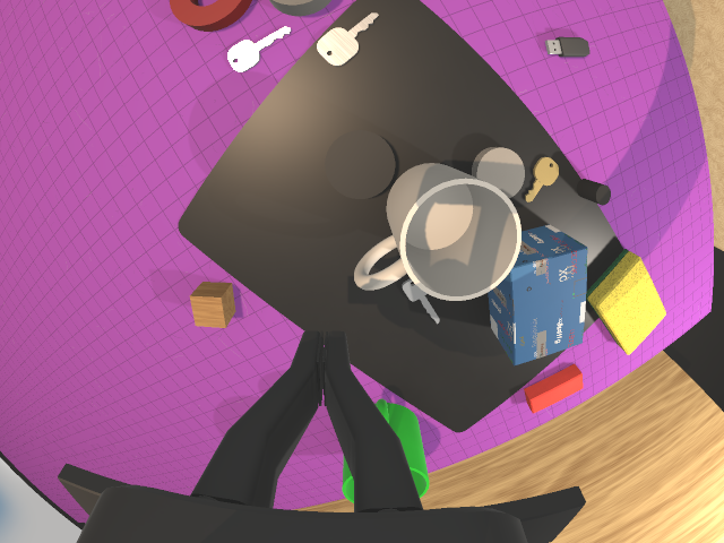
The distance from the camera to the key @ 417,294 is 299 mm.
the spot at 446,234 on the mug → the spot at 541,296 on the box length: 90 mm
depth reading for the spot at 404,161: 259 mm
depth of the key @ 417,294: 299 mm
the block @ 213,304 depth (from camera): 272 mm
